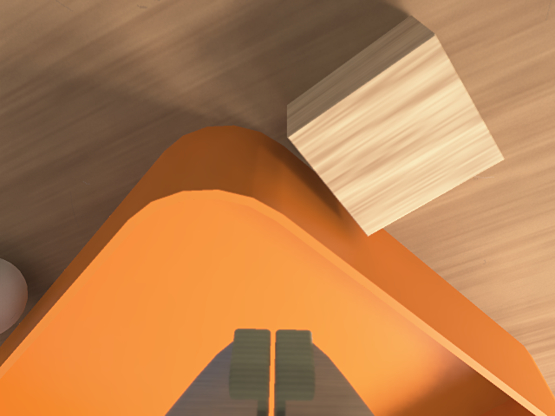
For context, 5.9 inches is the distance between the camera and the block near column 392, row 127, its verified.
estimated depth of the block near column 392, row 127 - 5.9 inches
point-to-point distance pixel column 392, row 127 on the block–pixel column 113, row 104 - 4.2 inches
